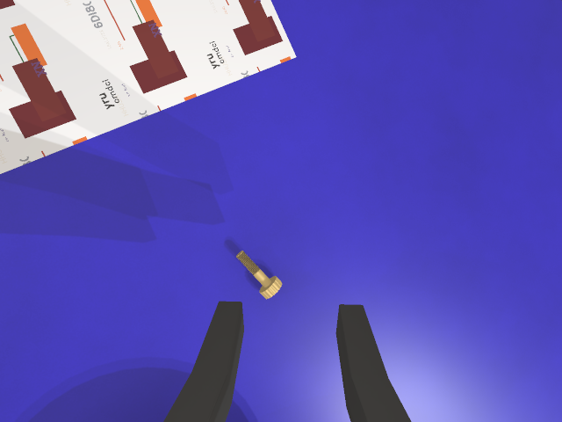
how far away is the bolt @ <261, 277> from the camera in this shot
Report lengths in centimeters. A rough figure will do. 17cm
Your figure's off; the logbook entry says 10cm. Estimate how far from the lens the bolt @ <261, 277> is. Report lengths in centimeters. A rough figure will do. 10cm
